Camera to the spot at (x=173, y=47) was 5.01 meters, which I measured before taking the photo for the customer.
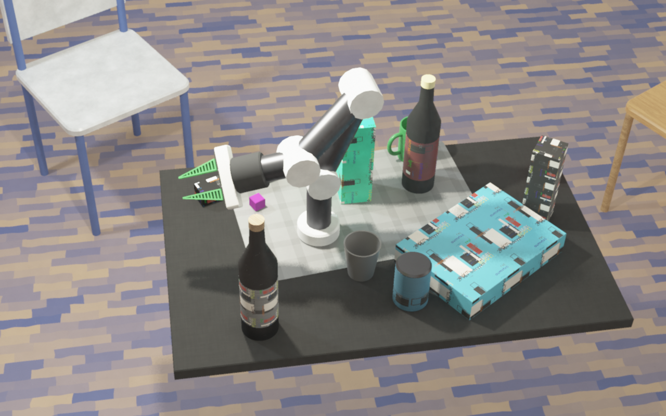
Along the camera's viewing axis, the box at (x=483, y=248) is 2.58 meters out.
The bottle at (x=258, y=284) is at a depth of 2.31 meters.
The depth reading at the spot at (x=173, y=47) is 5.01 meters.
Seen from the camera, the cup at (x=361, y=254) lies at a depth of 2.6 meters.
